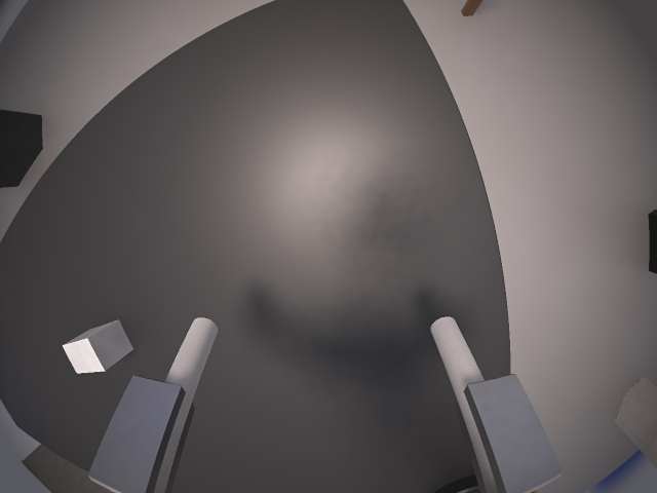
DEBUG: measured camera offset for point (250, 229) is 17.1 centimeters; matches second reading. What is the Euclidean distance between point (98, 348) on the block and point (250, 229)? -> about 17.7 centimeters
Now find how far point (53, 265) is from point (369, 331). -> about 34.6 centimeters
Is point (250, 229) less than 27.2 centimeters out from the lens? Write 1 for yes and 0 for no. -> 1
